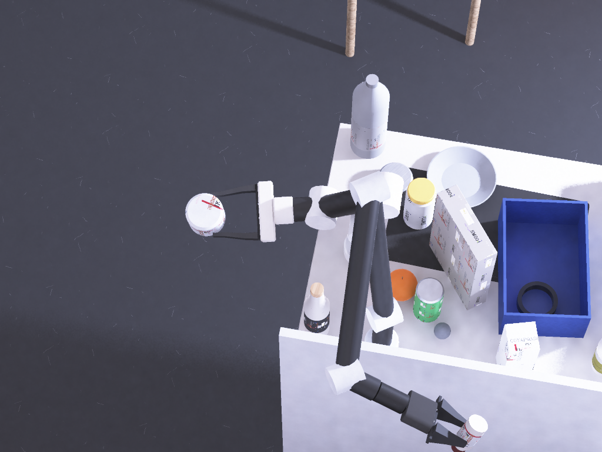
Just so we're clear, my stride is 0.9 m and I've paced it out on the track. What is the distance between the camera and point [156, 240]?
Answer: about 5.1 m
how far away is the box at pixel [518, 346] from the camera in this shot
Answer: about 3.8 m
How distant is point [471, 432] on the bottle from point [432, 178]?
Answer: about 0.9 m
